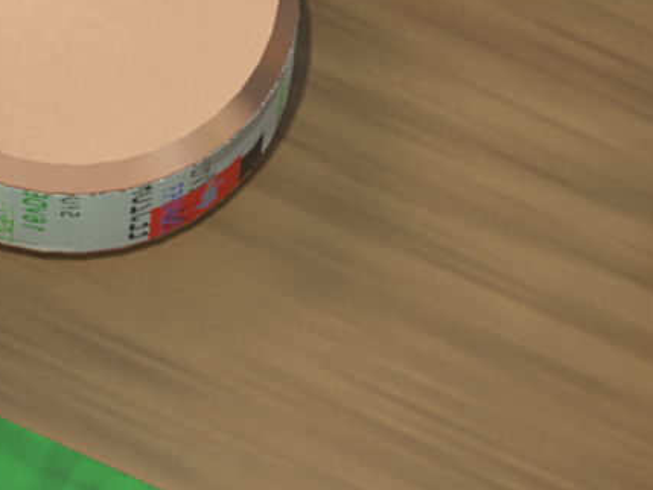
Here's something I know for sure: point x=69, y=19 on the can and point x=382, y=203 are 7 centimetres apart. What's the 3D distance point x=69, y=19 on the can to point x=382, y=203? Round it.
7 centimetres
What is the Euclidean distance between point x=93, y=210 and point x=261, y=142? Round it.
4 centimetres
